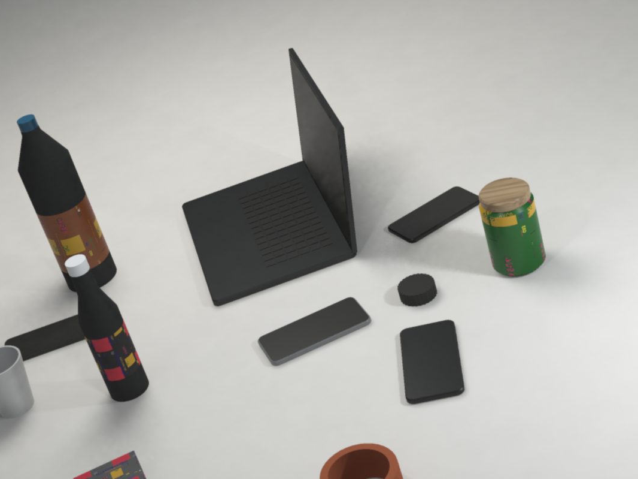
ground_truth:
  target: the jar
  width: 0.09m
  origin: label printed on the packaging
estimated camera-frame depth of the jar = 2.16m
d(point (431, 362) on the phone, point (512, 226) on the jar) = 0.27m
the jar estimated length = 0.17m
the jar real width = 0.09m
